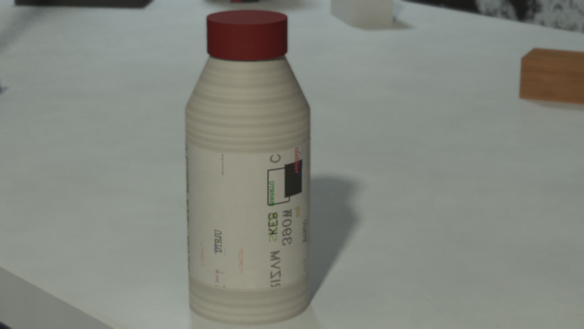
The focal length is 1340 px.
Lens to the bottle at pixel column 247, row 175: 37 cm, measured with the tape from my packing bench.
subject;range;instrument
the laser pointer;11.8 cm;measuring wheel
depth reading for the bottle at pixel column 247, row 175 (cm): 37
